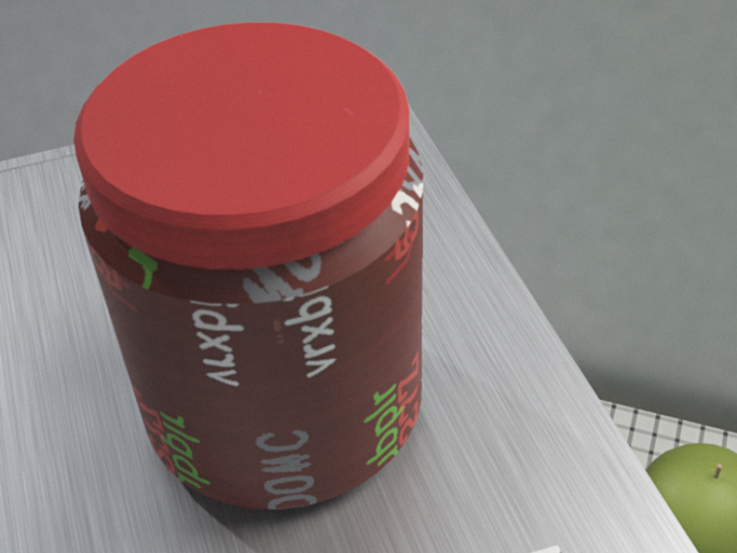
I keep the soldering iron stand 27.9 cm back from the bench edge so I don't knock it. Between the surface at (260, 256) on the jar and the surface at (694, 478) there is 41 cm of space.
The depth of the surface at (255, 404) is 23.6 cm.
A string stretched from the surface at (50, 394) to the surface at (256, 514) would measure 7.5 cm.
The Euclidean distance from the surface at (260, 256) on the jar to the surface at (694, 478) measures 41 cm.
